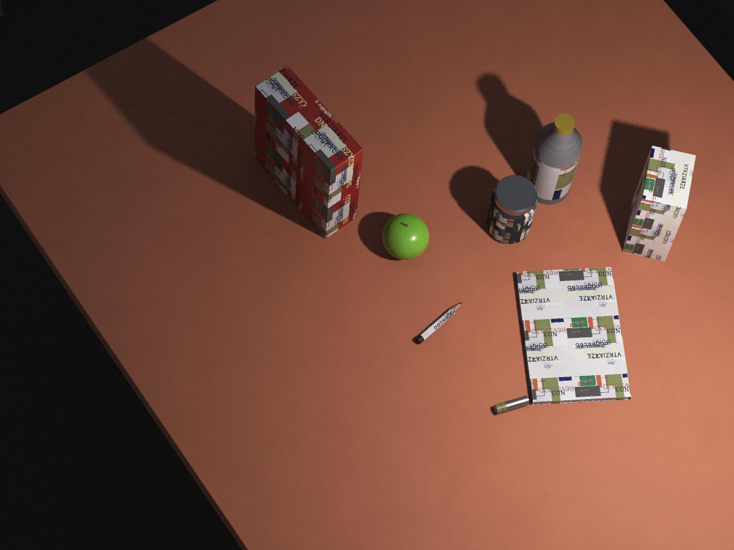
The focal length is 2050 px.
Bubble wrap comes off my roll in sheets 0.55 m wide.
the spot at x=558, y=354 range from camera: 3.02 m
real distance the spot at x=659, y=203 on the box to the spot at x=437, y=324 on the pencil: 0.37 m
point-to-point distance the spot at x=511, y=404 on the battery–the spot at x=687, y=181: 0.41 m
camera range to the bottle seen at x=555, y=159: 3.03 m
